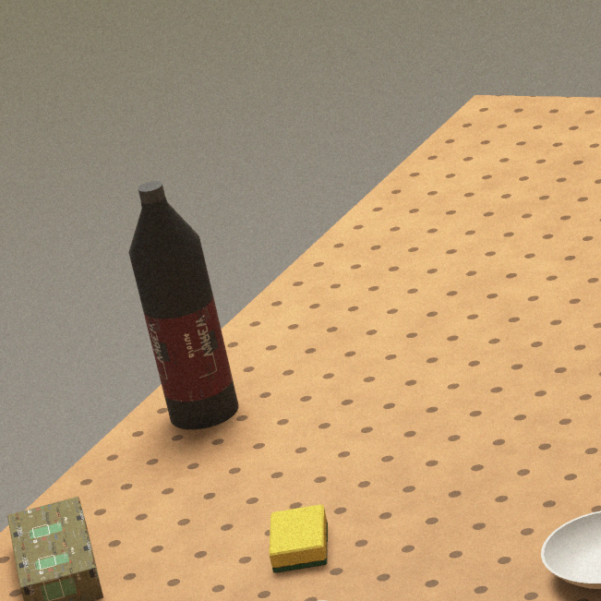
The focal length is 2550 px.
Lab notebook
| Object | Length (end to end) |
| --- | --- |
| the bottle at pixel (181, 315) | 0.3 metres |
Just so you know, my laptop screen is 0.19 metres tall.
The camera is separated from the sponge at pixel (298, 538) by 2.7 metres.
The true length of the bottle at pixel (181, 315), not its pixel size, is 0.3 metres.
